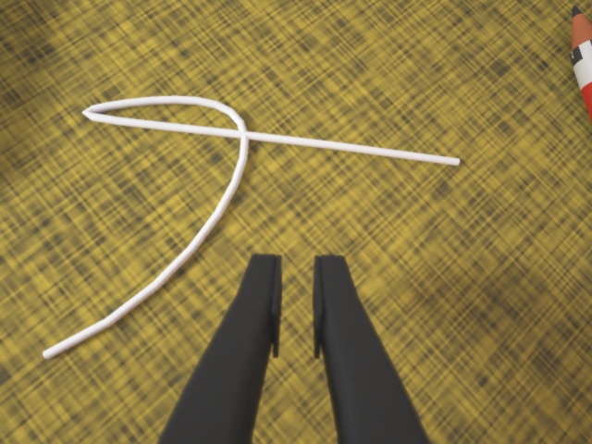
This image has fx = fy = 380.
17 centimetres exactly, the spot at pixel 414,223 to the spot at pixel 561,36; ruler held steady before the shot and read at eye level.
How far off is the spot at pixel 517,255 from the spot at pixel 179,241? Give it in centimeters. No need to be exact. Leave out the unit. 19
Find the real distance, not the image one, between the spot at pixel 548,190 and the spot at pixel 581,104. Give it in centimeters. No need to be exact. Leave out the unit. 7
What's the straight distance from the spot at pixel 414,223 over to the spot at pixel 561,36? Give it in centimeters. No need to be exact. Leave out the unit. 17
